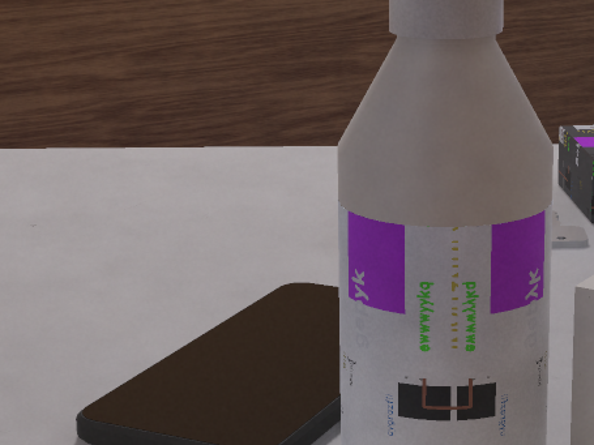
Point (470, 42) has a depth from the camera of 15.9 inches.
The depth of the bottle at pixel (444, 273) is 15.9 inches.
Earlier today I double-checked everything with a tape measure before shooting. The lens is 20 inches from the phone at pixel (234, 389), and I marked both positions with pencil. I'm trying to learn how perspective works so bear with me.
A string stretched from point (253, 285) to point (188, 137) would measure 92.3 inches.
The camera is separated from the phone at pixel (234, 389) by 20 inches.
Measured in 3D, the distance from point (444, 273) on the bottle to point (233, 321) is 7 inches.
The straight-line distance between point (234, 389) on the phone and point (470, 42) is 6.2 inches.
